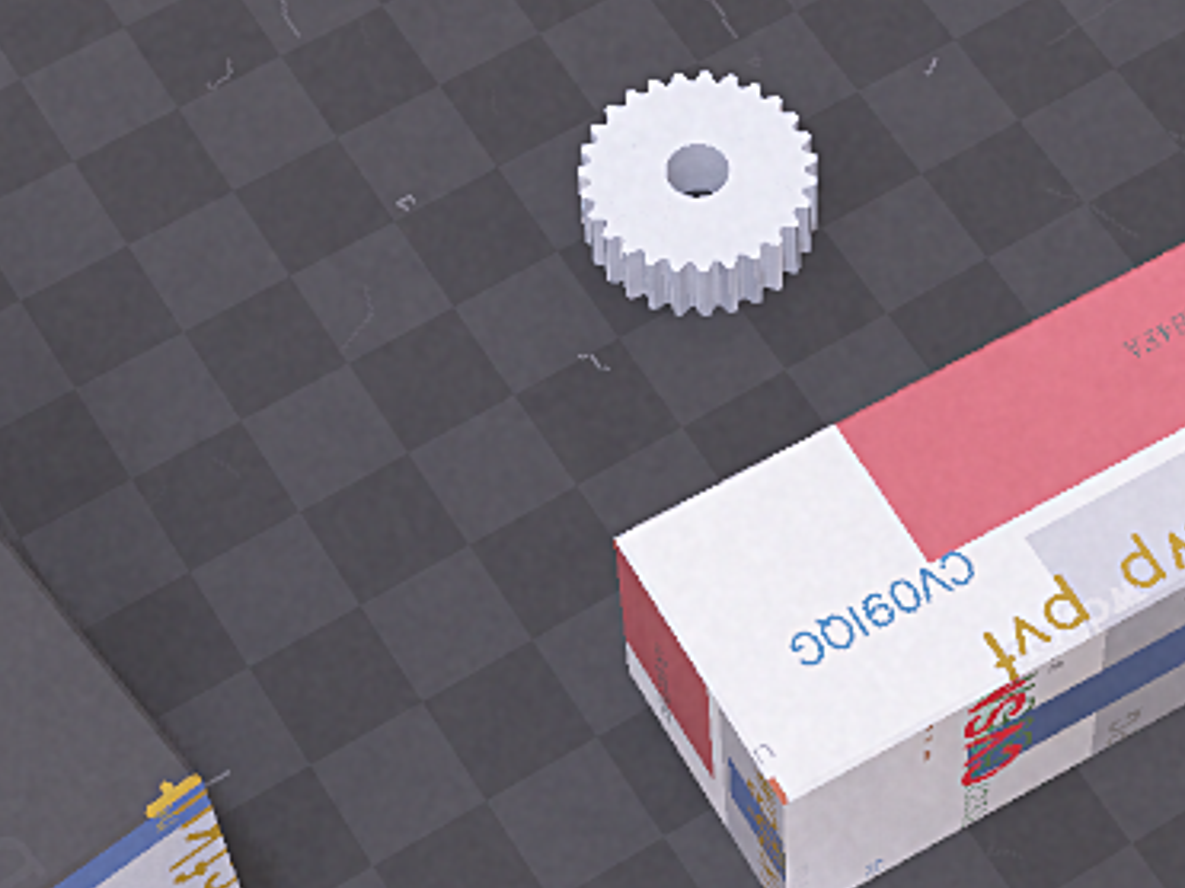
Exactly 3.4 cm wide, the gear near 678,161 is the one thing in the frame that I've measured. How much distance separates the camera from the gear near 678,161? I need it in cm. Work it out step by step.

Actual span = 3.4 cm (as stated)
Opposite edges: (582, 194), (816, 194)
Span in the image = 816 - 582 = 234 px
Focal length ~ 3900 px
Depth = focal length * actual span / span in the image = 3900 * 3.4 / 234 = 56.7 cm
